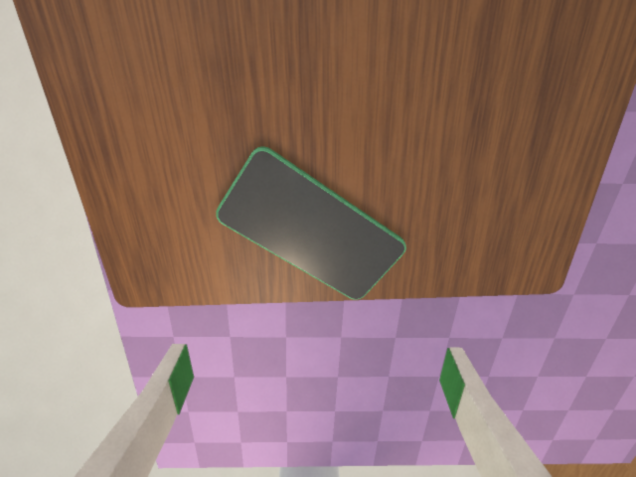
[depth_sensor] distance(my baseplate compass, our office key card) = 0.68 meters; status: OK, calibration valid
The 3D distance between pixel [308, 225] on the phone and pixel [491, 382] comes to 0.293 meters.
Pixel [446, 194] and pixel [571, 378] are 0.292 meters apart.
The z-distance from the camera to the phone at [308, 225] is 0.295 meters.
